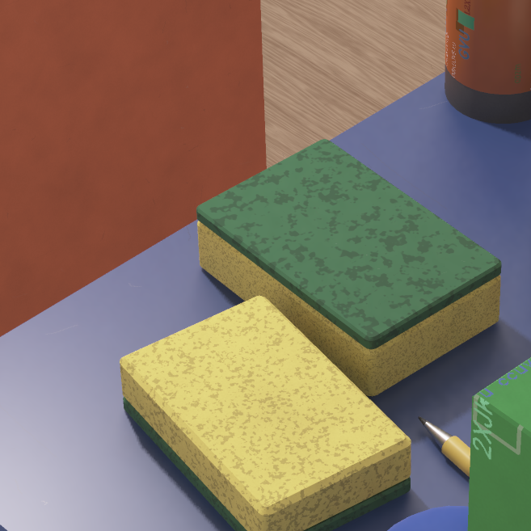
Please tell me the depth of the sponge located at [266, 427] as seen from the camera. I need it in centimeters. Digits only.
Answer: 89.4
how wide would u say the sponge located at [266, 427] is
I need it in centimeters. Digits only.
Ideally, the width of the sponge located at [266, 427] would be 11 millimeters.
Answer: 6.6
